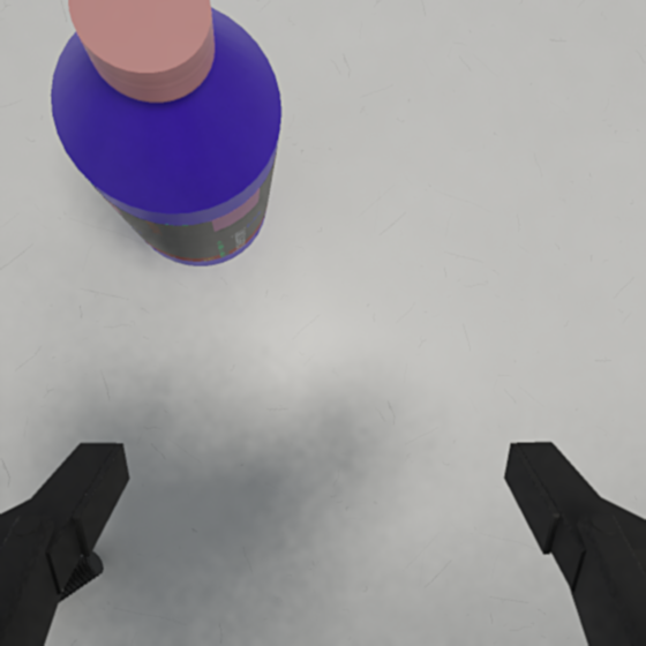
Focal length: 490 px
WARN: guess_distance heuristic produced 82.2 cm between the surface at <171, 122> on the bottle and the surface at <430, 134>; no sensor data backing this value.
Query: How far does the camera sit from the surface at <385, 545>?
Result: 25.6 cm
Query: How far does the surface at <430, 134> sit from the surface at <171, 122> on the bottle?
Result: 18.2 cm
